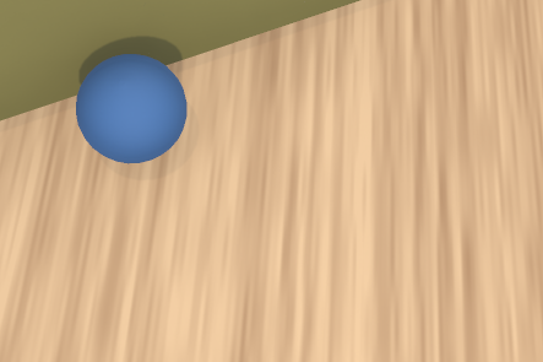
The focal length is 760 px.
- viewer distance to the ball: 8.8 inches
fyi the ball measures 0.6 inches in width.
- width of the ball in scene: 0.6 inches
